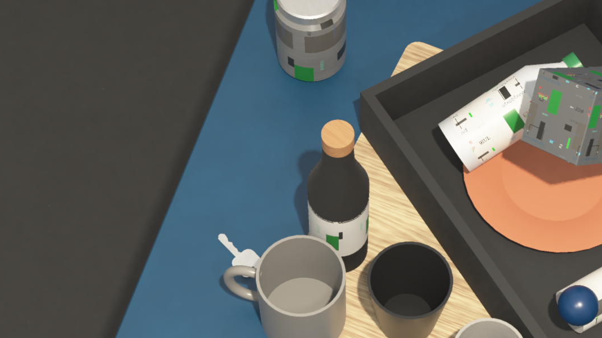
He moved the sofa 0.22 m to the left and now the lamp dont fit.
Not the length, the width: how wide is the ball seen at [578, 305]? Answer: about 0.04 m
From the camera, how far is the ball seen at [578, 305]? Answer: about 1.39 m
